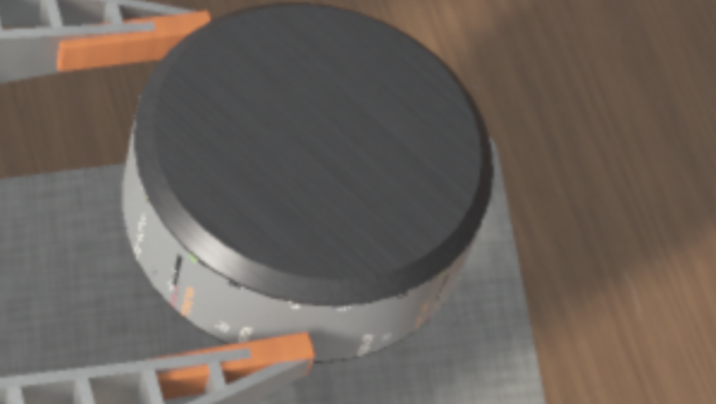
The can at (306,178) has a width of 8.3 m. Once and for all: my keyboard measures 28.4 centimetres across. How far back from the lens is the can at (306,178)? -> About 50.7 centimetres.
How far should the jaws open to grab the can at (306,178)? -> I think there's been a mix-up: it looks like 8.3 centimetres, not 8.3 m.
